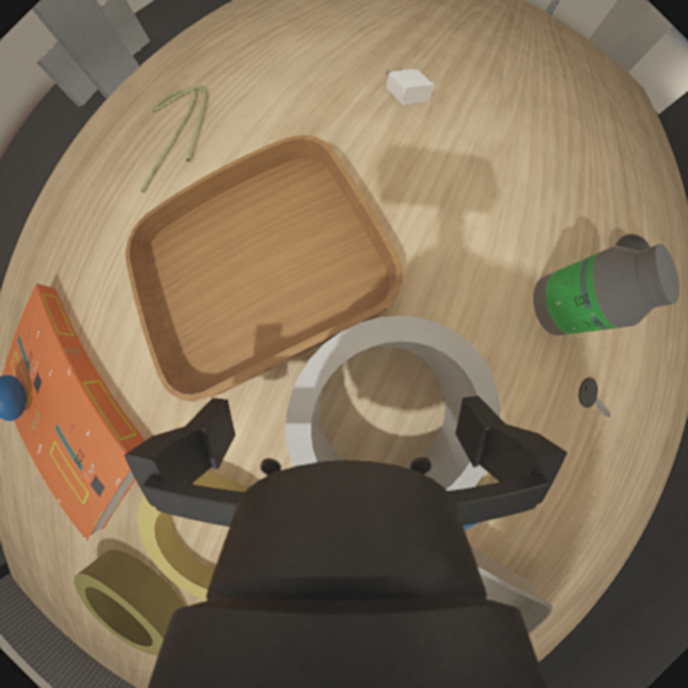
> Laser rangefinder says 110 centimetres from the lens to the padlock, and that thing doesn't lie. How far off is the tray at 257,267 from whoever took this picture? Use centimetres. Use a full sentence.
The distance between the lens and the tray at 257,267 is 16.3 centimetres.
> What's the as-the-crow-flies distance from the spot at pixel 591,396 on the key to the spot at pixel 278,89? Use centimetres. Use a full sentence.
Taking depth into account, the spot at pixel 591,396 on the key and the spot at pixel 278,89 are 36.7 centimetres apart.
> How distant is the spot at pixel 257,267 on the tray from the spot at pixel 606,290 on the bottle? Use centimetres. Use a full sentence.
The Euclidean distance from the spot at pixel 606,290 on the bottle to the spot at pixel 257,267 on the tray measures 19.8 centimetres.
